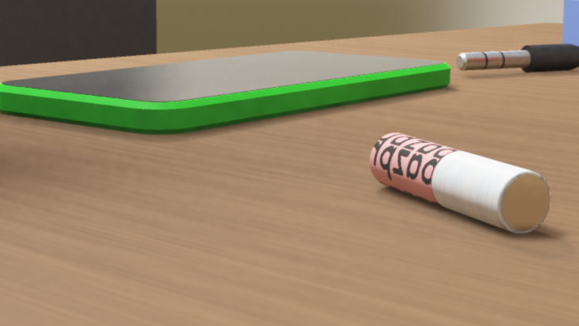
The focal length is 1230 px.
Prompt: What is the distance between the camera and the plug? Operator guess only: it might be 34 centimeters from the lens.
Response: Approximately 44.7 centimeters

